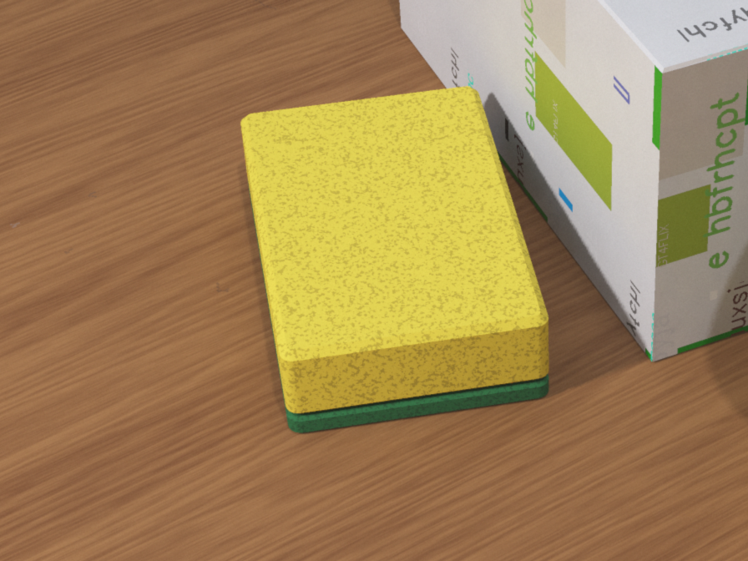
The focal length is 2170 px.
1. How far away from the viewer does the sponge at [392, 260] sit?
56.7 cm
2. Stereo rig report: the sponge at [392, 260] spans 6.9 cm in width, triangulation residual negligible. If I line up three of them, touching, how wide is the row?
20.7 cm
